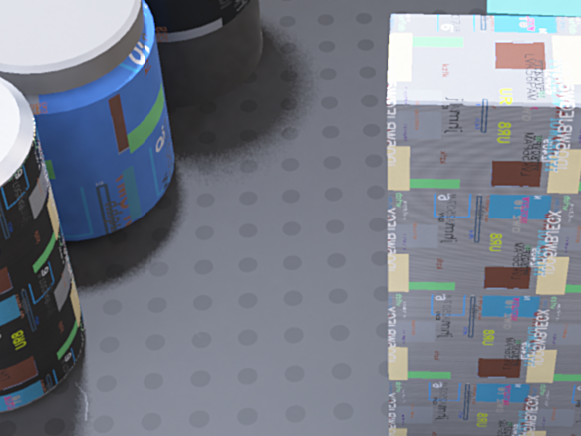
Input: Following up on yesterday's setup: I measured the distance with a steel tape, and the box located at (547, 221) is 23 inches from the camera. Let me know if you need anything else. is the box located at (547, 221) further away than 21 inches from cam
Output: Yes.
